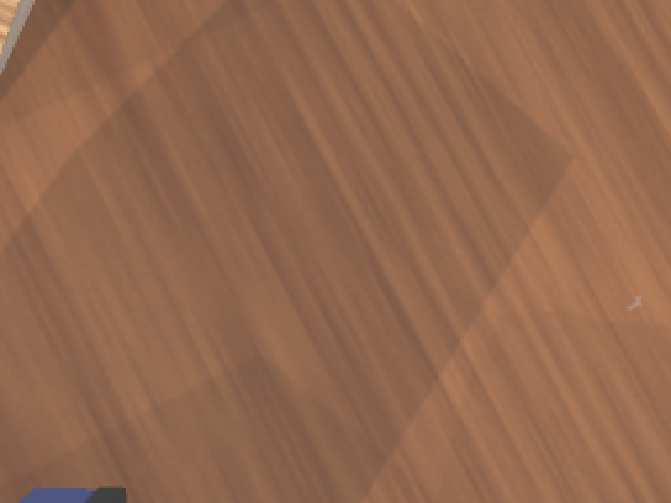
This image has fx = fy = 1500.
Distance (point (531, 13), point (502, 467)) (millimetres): 73
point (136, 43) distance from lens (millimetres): 209
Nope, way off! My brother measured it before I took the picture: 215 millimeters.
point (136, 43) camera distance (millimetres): 215
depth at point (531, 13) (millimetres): 241
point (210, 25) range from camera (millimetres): 220
